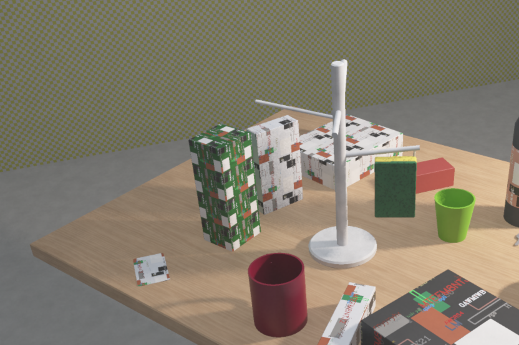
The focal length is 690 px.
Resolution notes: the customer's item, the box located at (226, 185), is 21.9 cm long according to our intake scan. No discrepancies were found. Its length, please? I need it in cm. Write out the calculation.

True size = 21.9 cm (from the question)
So the length is 21.9 cm.
